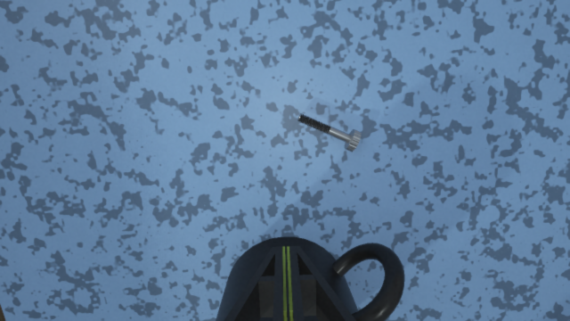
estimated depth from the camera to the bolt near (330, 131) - 19.6 cm
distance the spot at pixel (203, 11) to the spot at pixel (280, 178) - 11.9 cm
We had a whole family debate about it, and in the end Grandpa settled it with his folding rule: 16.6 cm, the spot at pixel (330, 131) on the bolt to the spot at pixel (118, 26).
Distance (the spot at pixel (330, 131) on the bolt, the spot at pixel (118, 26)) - 16.6 cm
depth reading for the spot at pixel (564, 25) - 21.8 cm
